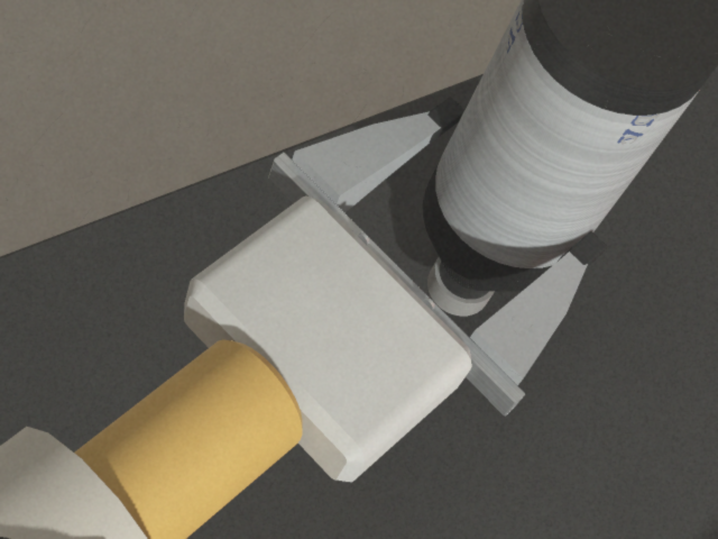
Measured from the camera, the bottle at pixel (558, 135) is 48.2 centimeters away.
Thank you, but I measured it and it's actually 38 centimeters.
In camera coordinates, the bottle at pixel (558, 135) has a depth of 38 centimeters.
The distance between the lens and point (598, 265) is 53 centimeters.
